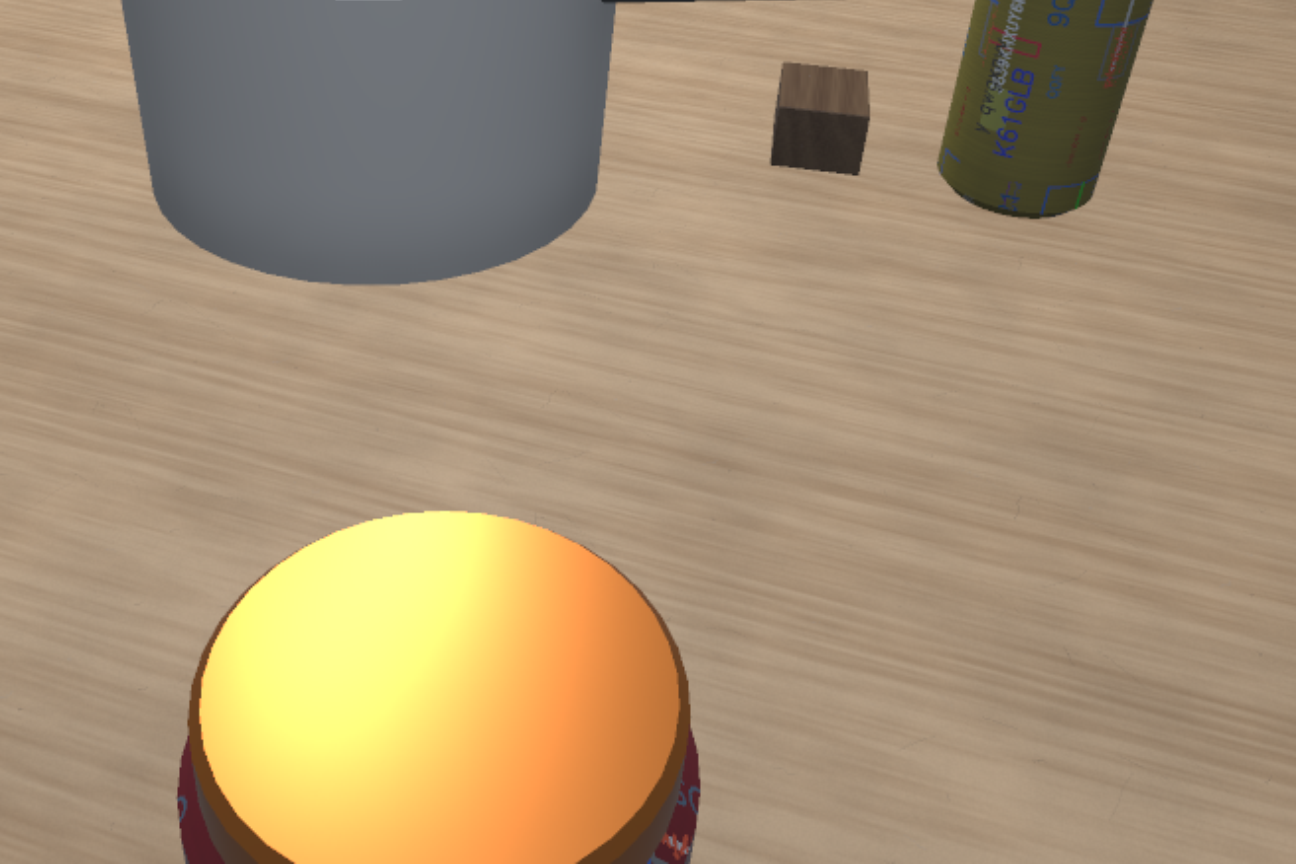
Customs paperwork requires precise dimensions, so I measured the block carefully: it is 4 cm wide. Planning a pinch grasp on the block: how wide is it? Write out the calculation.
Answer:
Real size ≈ 4.0 cm (given)
No estimate is needed, so the answer is 4.0 cm.
